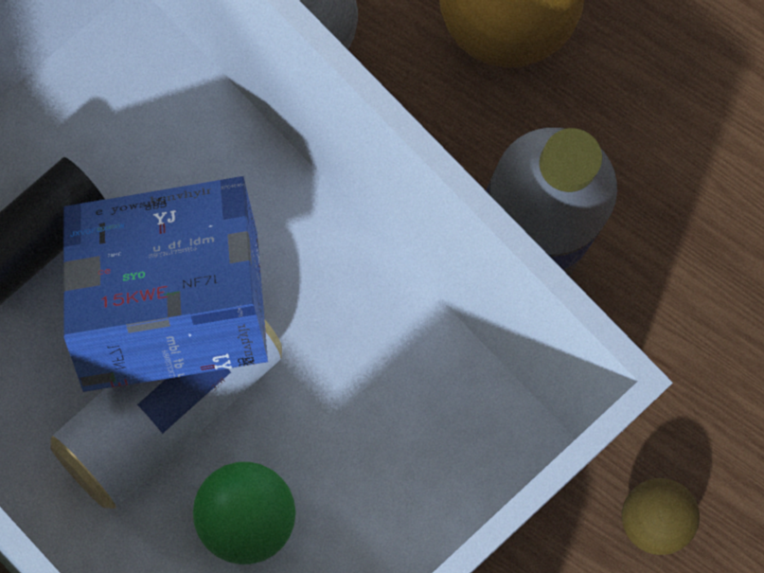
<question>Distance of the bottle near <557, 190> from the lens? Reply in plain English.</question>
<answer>About 115.8 cm from the camera.</answer>
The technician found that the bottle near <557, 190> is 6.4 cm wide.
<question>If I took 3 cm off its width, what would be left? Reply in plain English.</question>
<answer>That comes to 3.4 cm.</answer>
